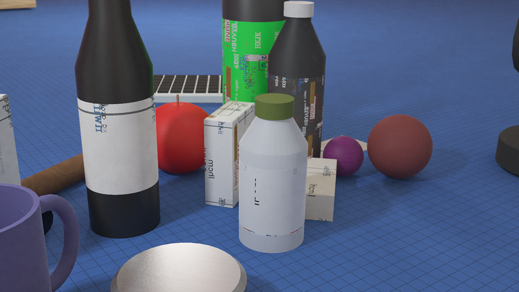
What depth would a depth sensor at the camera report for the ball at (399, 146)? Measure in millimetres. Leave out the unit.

549

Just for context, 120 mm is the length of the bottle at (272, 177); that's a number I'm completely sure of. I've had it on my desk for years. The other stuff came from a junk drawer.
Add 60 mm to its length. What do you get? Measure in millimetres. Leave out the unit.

180

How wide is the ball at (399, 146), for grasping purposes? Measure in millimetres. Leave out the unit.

62

